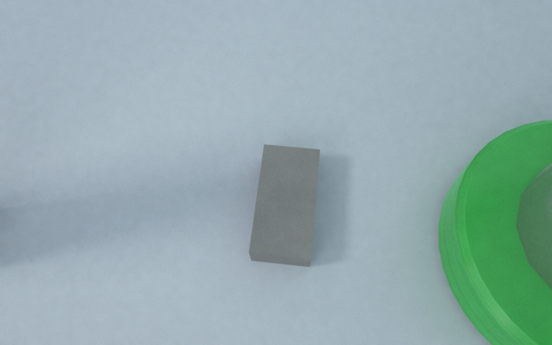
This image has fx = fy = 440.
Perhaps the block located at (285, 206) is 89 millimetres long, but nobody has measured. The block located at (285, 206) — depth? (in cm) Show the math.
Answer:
Actual span ≈ 6.9 cm
Opposite edges: (279, 263), (291, 146)
Span in the image = √((291 − 279)² + (263 − 146)²) = 118 px
Depth = focal length × actual span ÷ span in the image = 440 × 6.9 ÷ 118 = 25.7 cm
